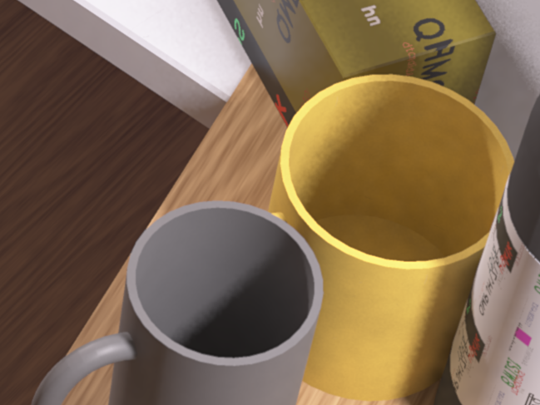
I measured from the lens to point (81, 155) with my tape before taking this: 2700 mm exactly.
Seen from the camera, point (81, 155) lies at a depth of 2700 mm.
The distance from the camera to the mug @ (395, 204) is 1426 mm.
